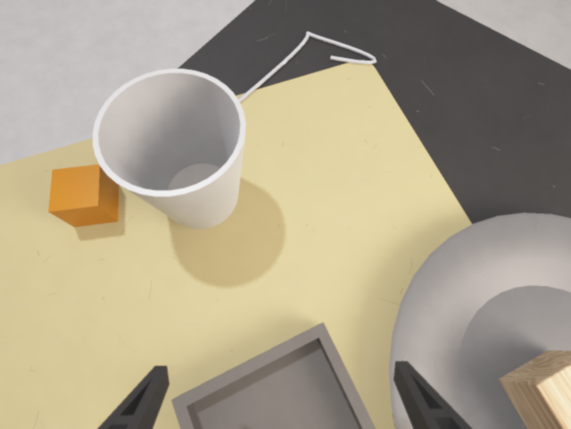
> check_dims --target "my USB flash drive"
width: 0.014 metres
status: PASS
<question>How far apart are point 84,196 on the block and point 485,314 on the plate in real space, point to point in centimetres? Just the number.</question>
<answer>29.6</answer>
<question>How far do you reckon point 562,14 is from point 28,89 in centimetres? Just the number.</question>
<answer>207.2</answer>
